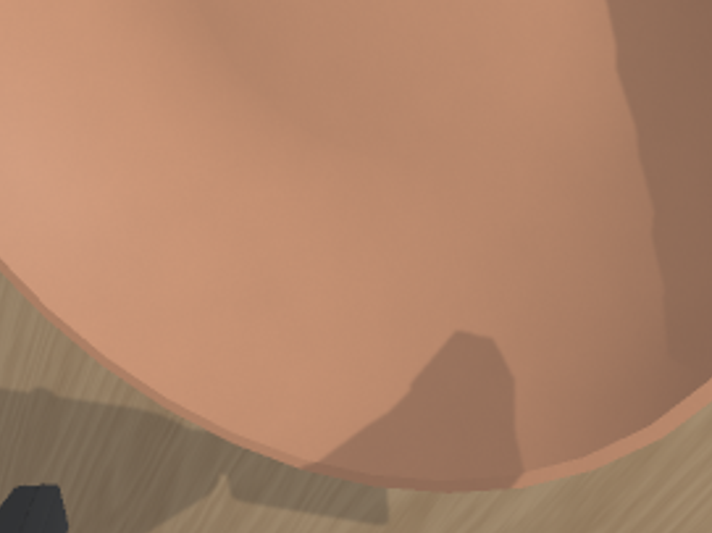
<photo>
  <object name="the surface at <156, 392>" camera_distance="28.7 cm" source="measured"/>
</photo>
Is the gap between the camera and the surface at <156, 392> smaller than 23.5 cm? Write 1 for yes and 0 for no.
0
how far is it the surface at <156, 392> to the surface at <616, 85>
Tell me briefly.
Taking depth into account, the surface at <156, 392> and the surface at <616, 85> are 12.2 cm apart.
